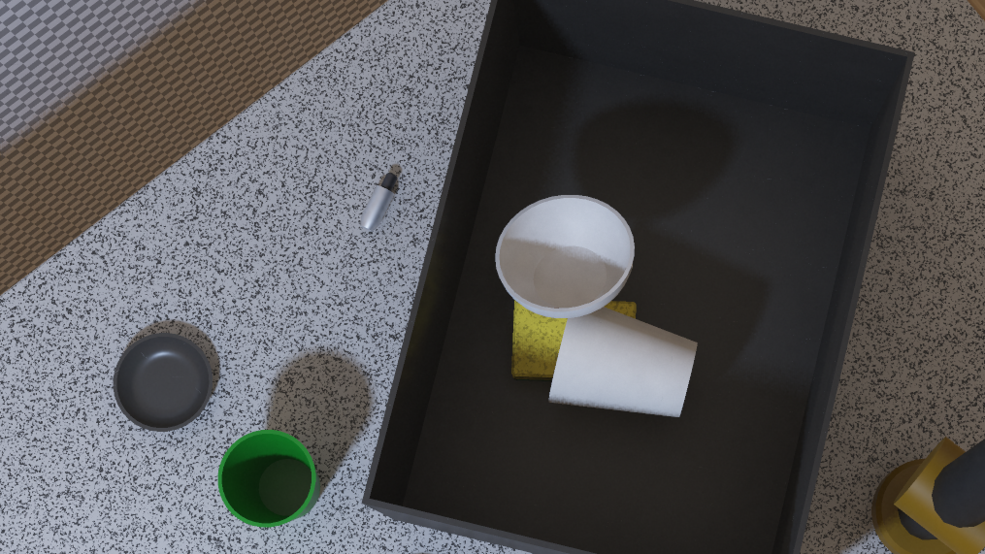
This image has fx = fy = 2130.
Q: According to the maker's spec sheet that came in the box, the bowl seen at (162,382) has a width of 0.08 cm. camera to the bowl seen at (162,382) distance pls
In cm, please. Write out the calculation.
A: 0.08 cm can't be right, so I'll go by the picture.
True size ≈ 7.7 cm
Endpoints: (113, 382), (212, 382)
Size in the image = 212 - 113 = 99 px
Distance from the camera = focal length × true size / size in the image = 2130 × 7.7 / 99 = 165.7 cm
